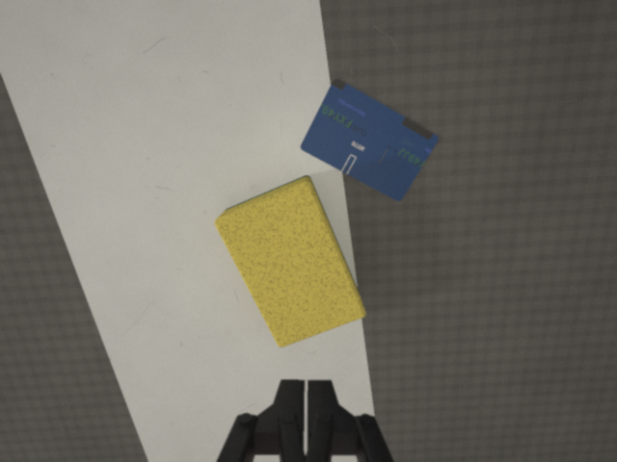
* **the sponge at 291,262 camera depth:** 242 millimeters
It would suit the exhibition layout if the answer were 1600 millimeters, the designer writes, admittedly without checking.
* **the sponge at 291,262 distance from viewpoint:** 242 millimeters
